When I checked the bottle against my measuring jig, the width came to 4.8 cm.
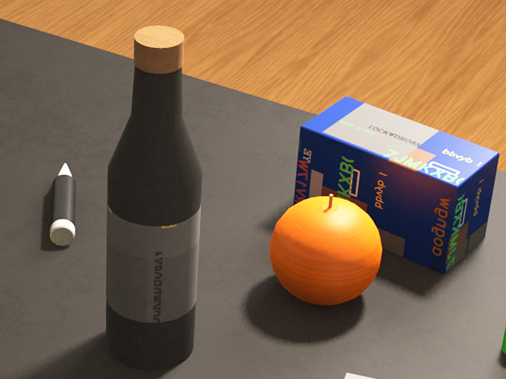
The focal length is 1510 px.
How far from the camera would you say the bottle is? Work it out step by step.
Physical size ~ 4.8 cm (from the question)
Edge pixels: (107, 196), (200, 199)
Size in pixels = sqrt((200 - 107)**2 + (199 - 196)**2) = 93 px
Distance from the camera = focal length * physical size / size in pixels = 1510 * 4.8 / 93 = 77.9 cm
